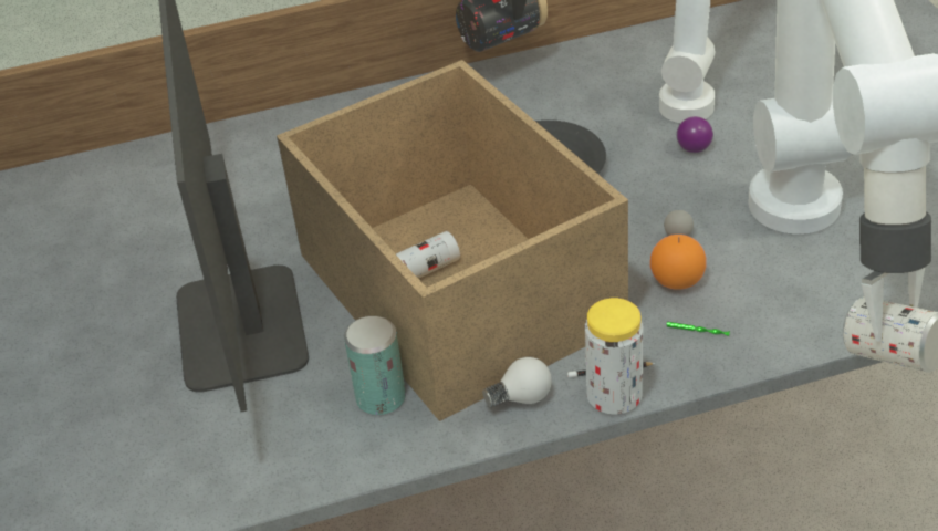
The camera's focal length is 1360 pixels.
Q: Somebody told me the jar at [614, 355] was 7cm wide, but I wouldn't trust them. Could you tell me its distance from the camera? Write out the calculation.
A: Real span ≈ 6.8 cm
Endpoints: (586, 356), (642, 356)
Span in pixels = 642 - 586 = 56 px
Depth = focal length * real span / span in pixels = 1360 * 6.8 / 56 = 165.1 cm
